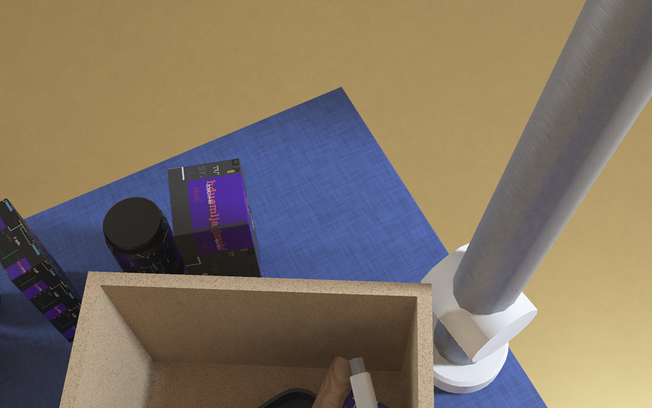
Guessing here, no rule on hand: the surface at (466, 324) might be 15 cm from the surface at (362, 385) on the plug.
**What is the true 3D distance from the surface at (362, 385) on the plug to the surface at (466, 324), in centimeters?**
approximately 11.1 cm

